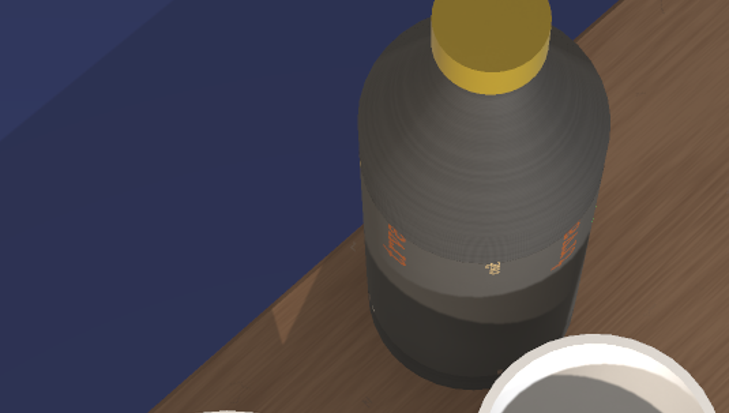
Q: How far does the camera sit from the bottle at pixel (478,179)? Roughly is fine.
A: About 56 centimetres
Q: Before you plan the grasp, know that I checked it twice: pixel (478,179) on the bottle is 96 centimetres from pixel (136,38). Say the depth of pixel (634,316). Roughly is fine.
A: About 71 centimetres
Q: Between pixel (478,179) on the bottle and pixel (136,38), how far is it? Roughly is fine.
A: 96 centimetres
